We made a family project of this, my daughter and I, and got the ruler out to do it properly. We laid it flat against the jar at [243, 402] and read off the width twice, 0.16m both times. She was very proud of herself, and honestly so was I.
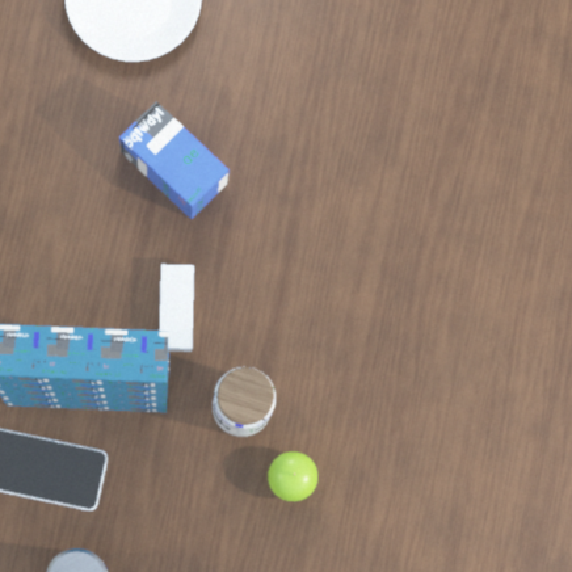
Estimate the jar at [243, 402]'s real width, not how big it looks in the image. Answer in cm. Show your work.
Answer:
True span ≈ 16.0 cm (given)
No estimate is needed, so the answer is 16.0 cm.
